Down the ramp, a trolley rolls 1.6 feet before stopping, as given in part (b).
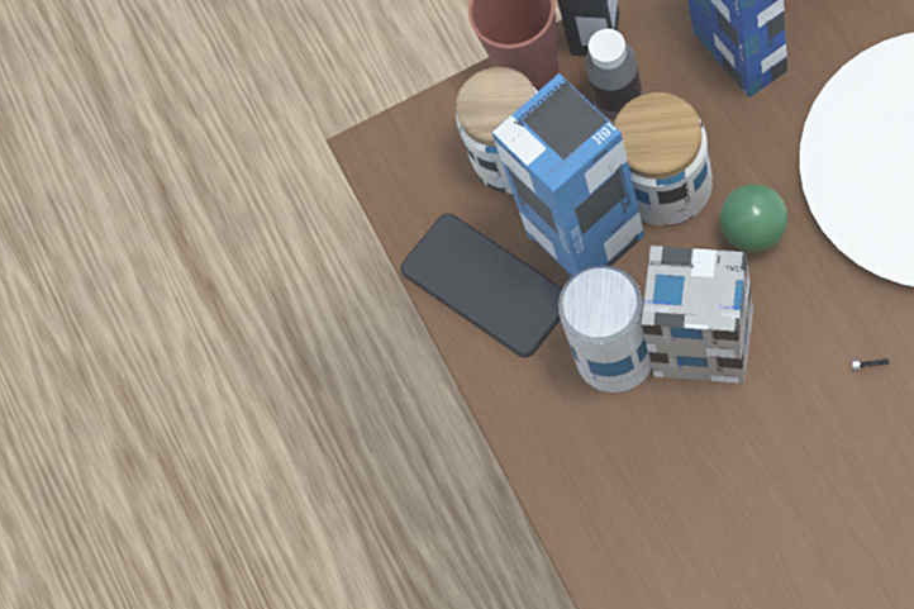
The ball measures 0.2 feet across.
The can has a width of 0.2 feet.
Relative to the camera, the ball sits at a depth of 5.8 feet.
